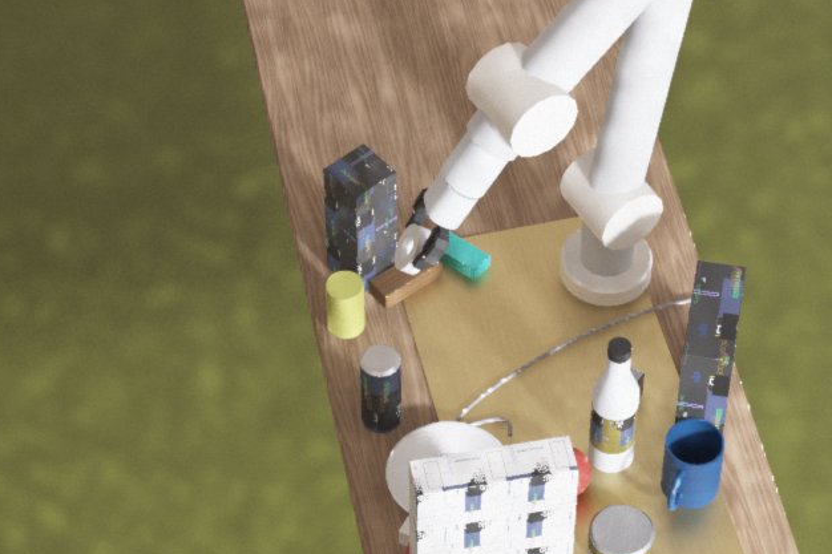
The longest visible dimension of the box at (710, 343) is 0.2 meters.
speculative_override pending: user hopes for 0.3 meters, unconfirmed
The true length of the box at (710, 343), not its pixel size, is 0.2 meters.
